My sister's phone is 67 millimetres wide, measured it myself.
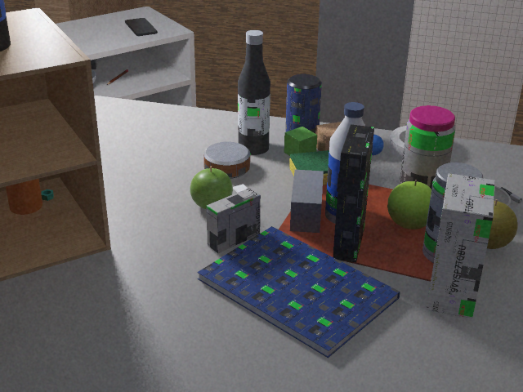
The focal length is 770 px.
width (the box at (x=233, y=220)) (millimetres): 91
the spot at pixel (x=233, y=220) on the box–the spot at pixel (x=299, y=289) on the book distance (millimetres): 160
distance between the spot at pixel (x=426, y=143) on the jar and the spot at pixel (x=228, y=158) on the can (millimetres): 350
